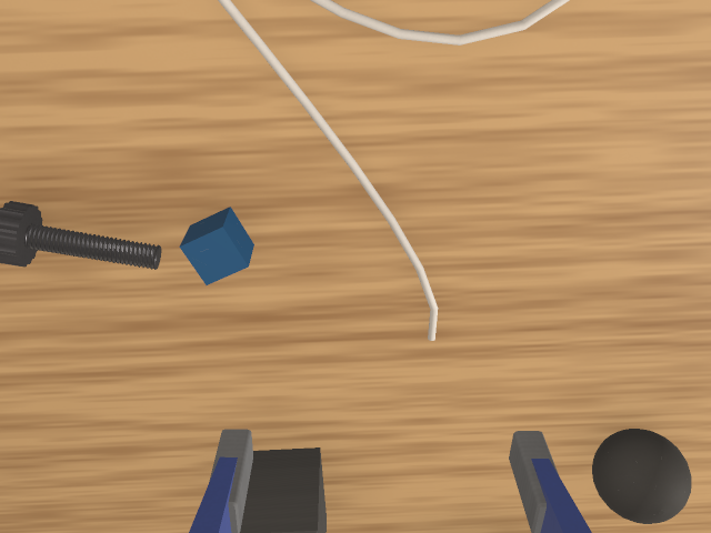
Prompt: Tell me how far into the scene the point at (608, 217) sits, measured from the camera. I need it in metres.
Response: around 0.25 m

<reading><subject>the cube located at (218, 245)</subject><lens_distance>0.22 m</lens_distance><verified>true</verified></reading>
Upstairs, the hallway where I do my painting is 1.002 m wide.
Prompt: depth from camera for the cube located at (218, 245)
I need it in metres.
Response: 0.22 m

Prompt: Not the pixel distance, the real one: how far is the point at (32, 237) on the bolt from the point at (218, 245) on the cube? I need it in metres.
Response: around 0.066 m

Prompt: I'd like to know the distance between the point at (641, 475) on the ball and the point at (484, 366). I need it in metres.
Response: around 0.079 m

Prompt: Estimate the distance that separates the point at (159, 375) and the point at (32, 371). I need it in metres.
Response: around 0.054 m

